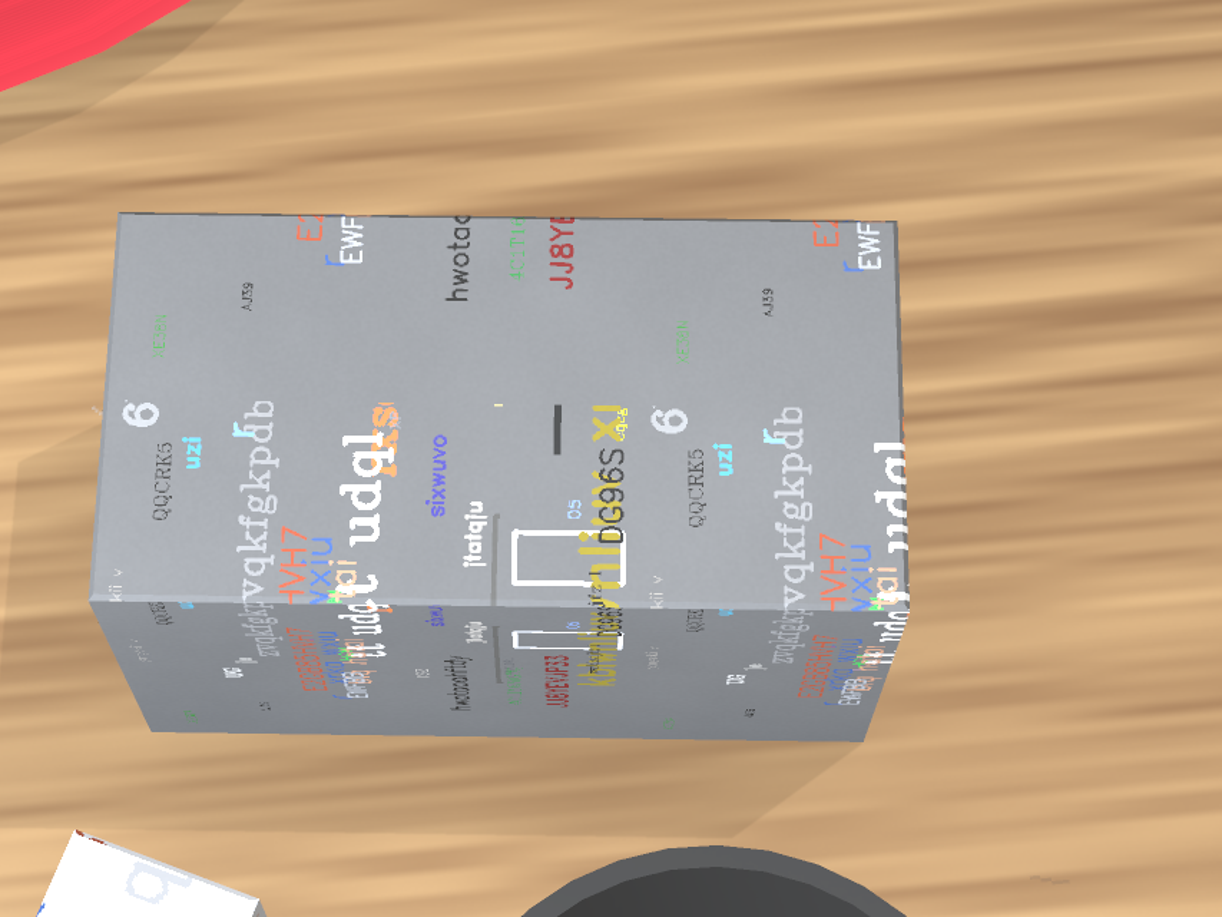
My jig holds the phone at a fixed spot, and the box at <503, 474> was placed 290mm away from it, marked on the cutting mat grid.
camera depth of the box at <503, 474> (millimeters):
290
